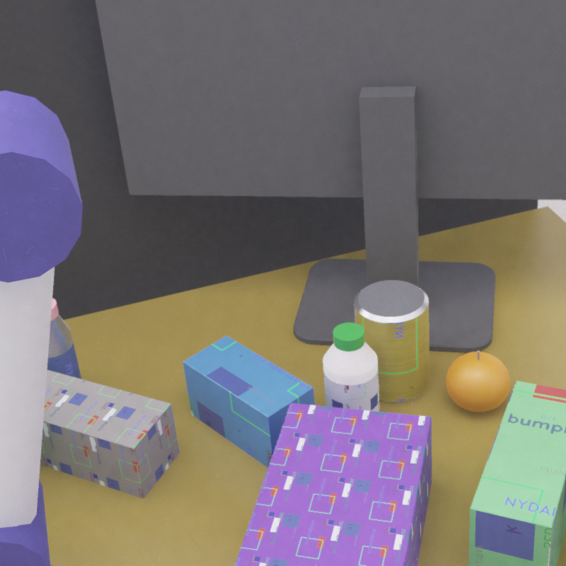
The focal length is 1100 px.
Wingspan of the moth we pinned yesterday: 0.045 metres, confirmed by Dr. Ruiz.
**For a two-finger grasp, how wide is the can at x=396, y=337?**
0.064 metres

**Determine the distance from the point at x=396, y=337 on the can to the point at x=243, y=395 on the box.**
0.165 metres

